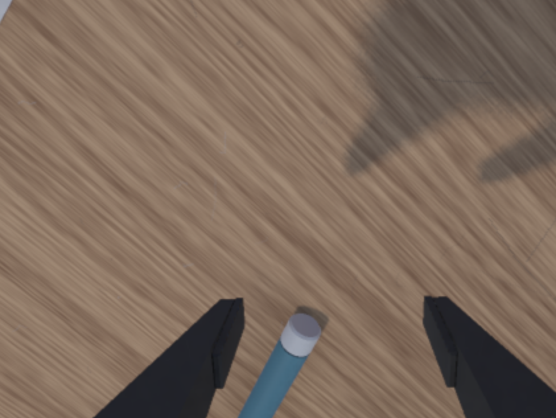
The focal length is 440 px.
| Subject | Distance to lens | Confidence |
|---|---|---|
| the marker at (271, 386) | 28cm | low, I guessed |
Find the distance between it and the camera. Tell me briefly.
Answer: I'd say 20.9cm.
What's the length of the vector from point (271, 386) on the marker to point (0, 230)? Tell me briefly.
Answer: Around 15cm.
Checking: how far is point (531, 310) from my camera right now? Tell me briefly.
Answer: It's roughly 17.7cm from the lens.
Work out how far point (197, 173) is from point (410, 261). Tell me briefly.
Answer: Estimated: 9.6cm.
